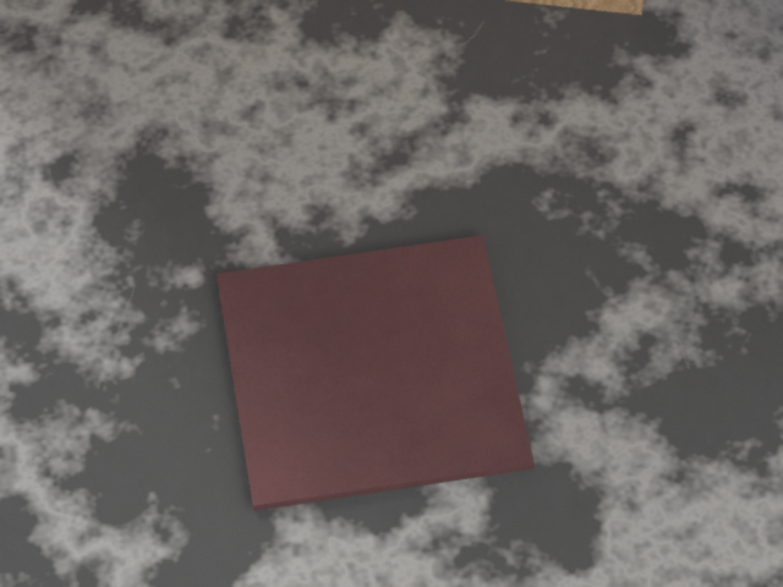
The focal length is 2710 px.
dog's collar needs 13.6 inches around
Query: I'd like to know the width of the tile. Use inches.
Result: 2.9 inches
